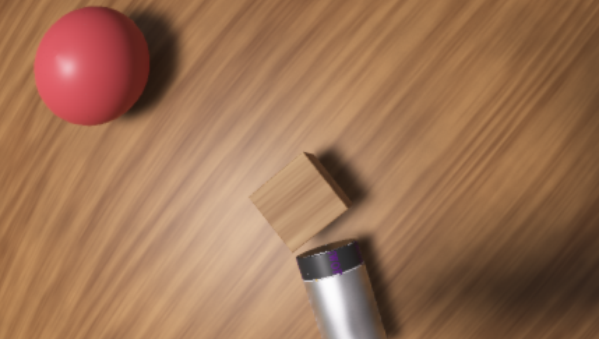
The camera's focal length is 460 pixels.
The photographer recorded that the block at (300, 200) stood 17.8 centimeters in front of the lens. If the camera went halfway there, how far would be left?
8.9 centimeters
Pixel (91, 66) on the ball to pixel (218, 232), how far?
9.5 centimeters
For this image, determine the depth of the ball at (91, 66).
17.2 centimeters
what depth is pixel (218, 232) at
21.4 centimeters
